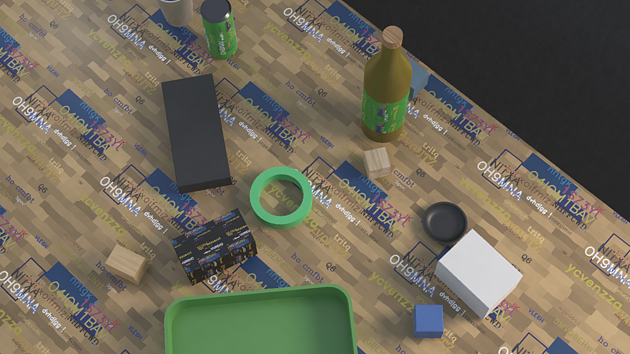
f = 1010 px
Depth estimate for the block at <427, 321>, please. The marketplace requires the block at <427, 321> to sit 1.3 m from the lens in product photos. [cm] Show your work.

Physical size: about 4.6 cm
Opposite edges: (413, 321), (442, 321)
Size in pixels = 442 - 413 = 29 px
Distance from the camera = focal length * physical size / size in pixels = 1010 * 4.6 / 29 = 160.2 cm
